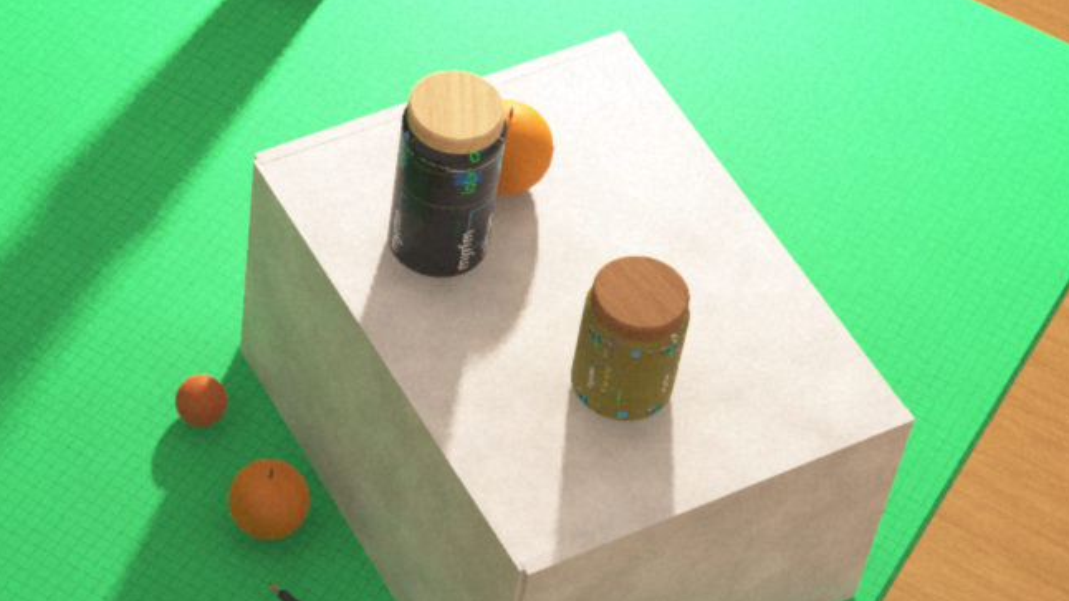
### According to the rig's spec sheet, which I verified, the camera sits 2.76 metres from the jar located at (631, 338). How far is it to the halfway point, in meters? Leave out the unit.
1.38

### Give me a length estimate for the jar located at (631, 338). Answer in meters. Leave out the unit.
0.15

